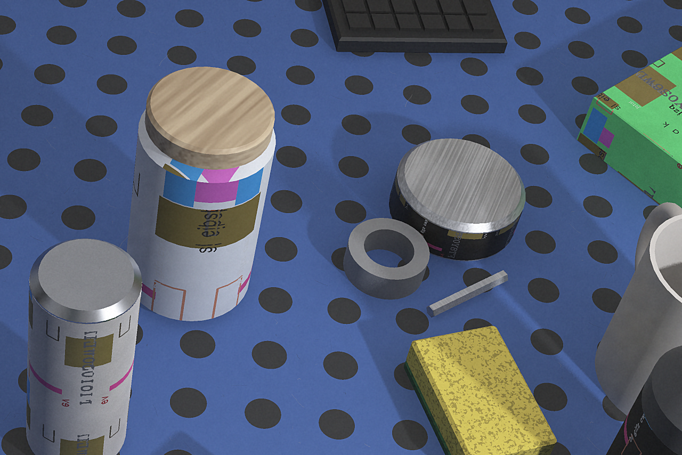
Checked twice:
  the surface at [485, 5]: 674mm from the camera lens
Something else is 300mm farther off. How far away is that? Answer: 974mm
